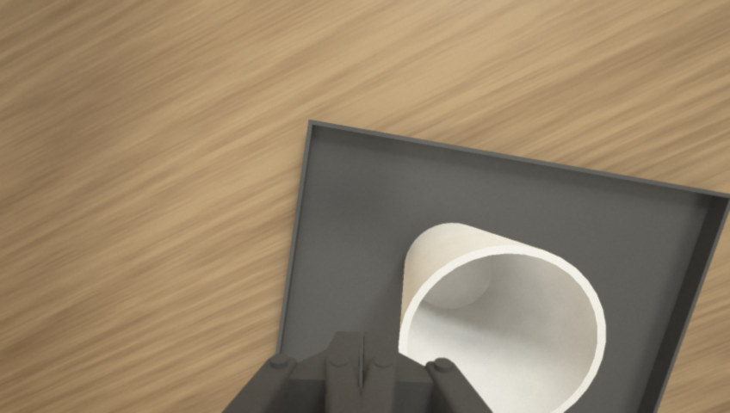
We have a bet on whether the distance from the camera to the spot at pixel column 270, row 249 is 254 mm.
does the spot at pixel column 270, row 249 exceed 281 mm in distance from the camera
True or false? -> False.
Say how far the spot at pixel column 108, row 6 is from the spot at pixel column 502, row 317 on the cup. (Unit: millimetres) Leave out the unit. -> 262
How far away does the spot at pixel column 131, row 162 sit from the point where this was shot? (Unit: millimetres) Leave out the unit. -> 211
